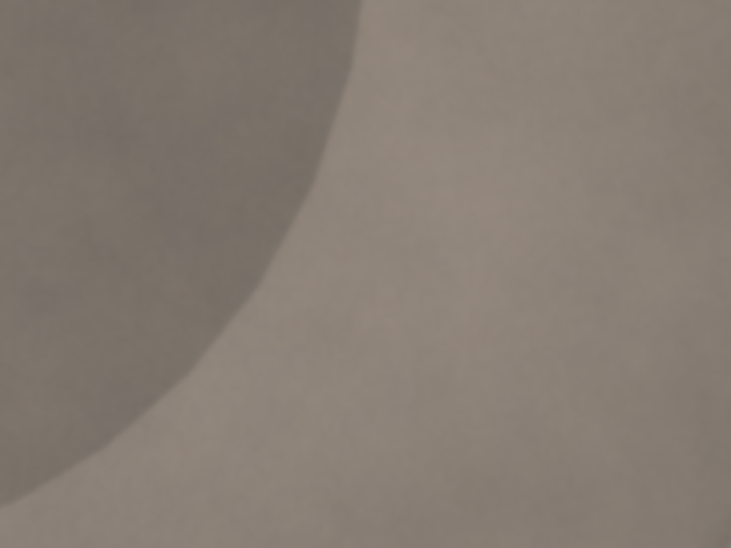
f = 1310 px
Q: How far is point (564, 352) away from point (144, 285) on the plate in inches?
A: 1.8 inches.
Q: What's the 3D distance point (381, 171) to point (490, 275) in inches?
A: 0.6 inches.
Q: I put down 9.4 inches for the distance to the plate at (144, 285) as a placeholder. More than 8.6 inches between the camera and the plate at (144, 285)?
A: Nope.
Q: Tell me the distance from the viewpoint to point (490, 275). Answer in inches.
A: 5.3 inches.
